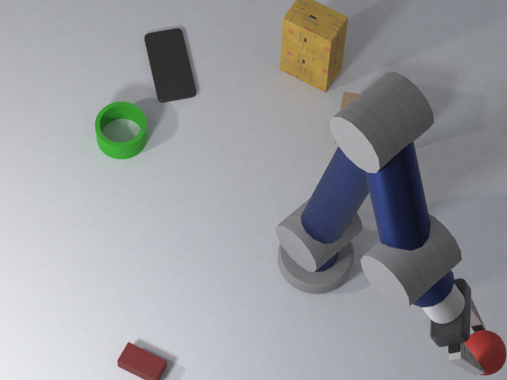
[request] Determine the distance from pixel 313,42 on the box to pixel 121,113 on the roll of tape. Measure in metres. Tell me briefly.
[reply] Just about 0.37 metres.
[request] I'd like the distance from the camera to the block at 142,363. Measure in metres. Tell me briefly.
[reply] Depth: 2.86 metres.
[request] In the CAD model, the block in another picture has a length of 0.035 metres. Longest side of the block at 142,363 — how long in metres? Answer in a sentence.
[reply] My estimate is 0.08 metres.
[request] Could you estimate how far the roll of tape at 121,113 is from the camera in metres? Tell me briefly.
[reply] 3.1 metres from the camera.
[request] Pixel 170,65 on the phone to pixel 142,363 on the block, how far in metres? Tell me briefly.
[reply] About 0.6 metres.
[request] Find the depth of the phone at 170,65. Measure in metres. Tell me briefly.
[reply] Estimated at 3.16 metres.
